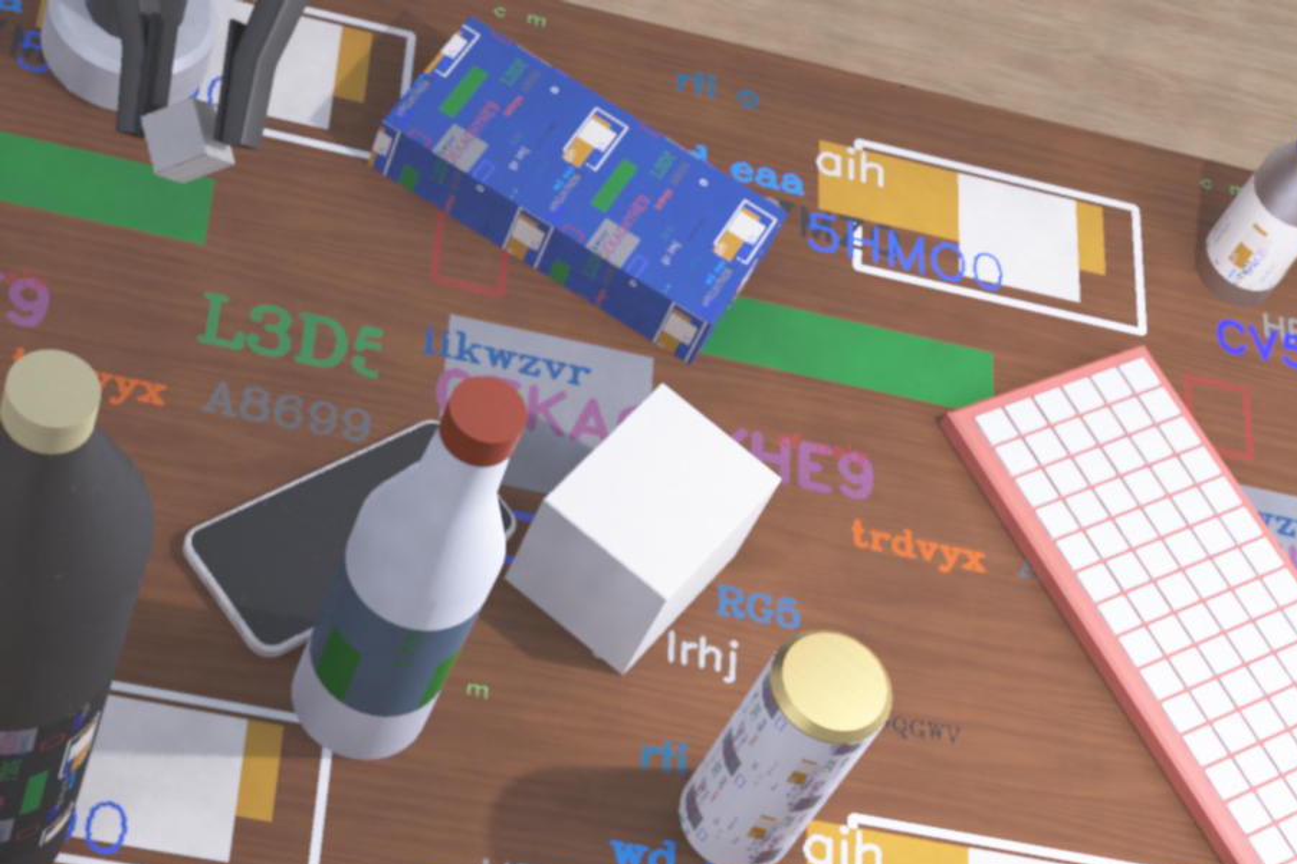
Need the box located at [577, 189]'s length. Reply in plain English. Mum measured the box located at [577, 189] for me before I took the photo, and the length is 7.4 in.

I'll go with the given 7.4 in.

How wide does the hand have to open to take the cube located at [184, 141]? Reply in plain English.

0.9 in wide.

